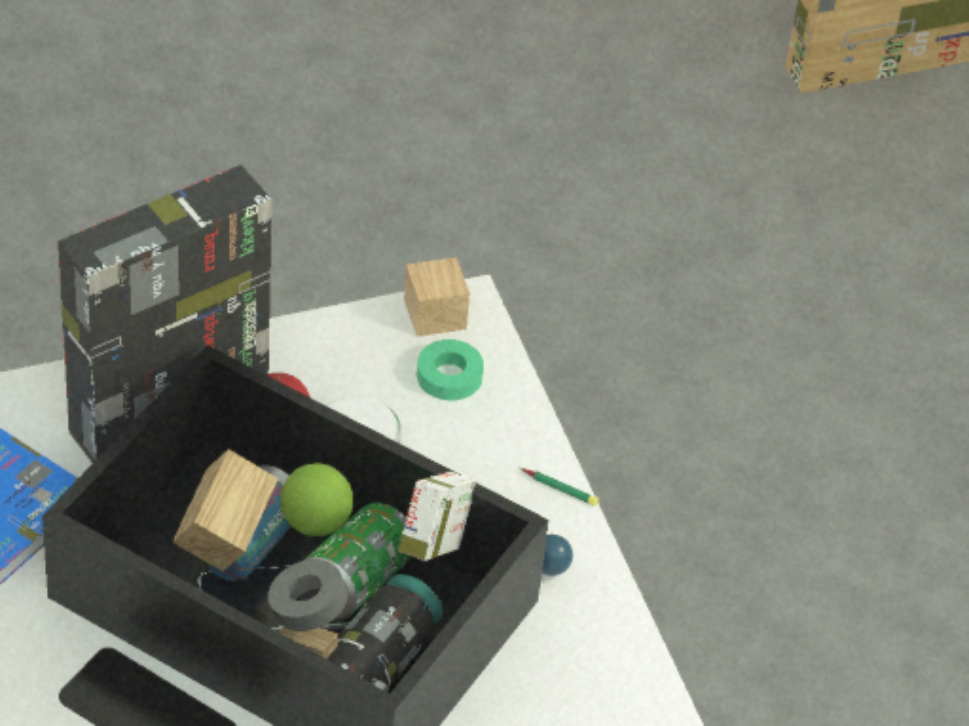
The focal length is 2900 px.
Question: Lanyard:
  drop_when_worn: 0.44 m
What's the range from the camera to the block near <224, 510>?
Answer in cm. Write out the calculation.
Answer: Actual span ≈ 6.2 cm
Edges: (194, 495), (256, 524)
Span in the image = √((256 − 194)² + (524 − 495)²) = 68 px
Depth = focal length × actual span / span in the image = 2900 × 6.2 / 68 = 264.4 cm
